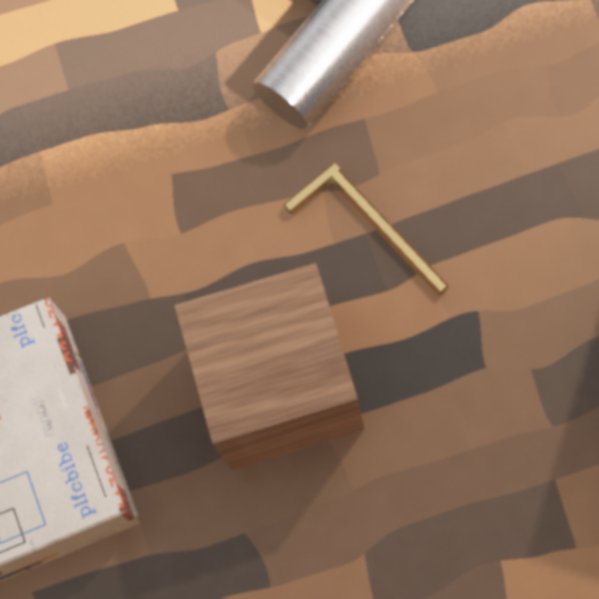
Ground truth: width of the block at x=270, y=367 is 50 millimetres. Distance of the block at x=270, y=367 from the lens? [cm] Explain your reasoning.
Real size = 5.0 cm, as given
Edges: (198, 389), (340, 346)
Size in pixels = √((340 − 198)² + (389 − 346)²) = 148 px
Focal length ≈ 1570 px
Distance = focal length × real size / size in pixels = 1570 × 5.0 / 148 = 53.0 cm
